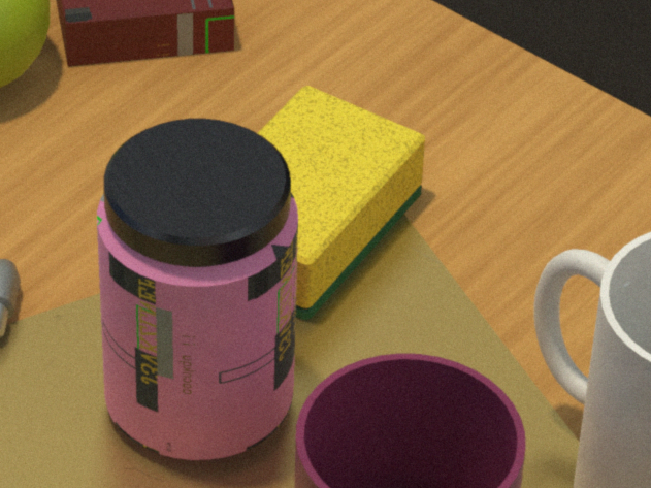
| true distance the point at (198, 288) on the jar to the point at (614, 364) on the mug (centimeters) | 15 |
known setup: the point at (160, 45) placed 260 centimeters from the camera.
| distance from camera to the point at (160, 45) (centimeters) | 260 |
